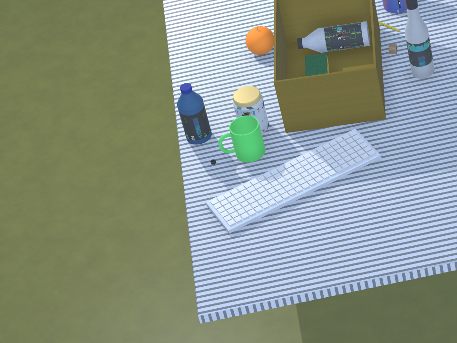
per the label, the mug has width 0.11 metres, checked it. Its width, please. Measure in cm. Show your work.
True span ≈ 11.0 cm (your figure)
No estimate is needed, so the answer is 11.0 cm.
